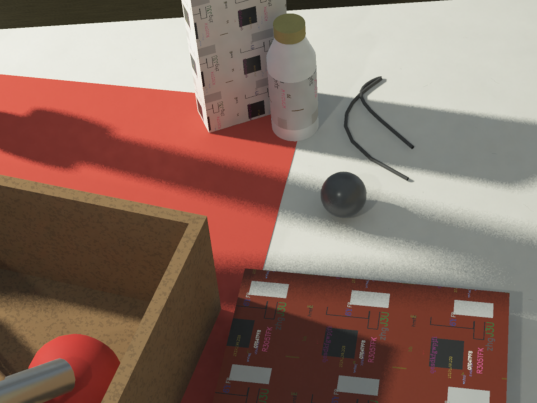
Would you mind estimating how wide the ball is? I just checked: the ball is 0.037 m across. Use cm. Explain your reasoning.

Actual size = 3.7 cm (from the question)
Answer: 3.7 cm
